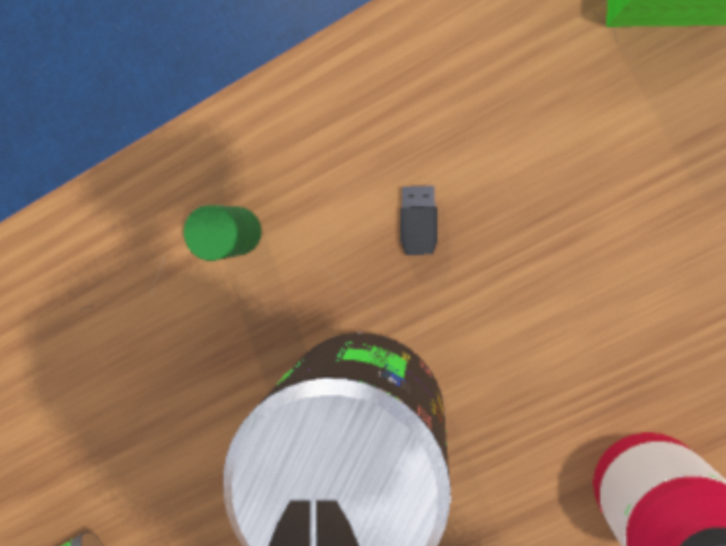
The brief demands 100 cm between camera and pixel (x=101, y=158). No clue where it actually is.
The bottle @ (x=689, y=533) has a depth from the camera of 25.8 cm.
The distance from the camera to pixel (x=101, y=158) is 121.6 cm.
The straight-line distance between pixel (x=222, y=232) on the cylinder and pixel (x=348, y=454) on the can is 10.9 cm.
